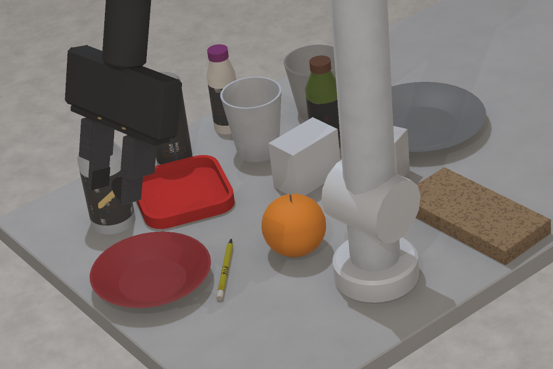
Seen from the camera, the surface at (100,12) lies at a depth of 14.5 ft.
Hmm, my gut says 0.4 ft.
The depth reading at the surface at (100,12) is 14.5 ft.
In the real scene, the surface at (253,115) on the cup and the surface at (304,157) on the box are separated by 0.4 ft, point to point.
